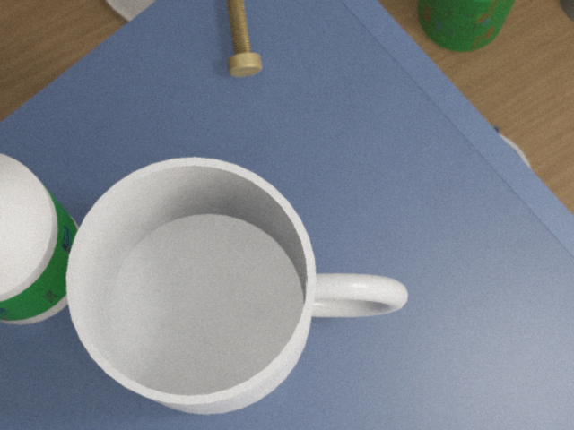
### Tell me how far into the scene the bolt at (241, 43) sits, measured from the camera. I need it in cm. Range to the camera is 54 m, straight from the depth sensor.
That 54 m doesn't fit this picture. I'd estimate 53.9 cm.

